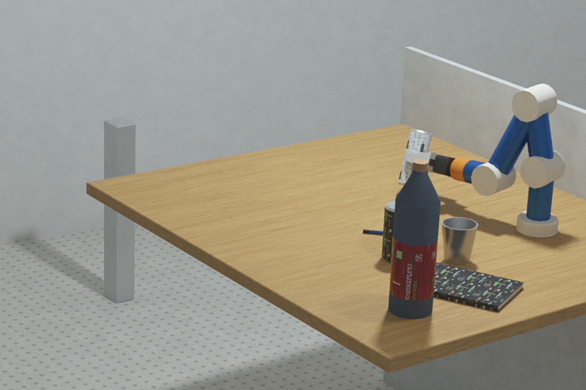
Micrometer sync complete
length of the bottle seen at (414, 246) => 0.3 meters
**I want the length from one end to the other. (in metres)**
0.3 meters.

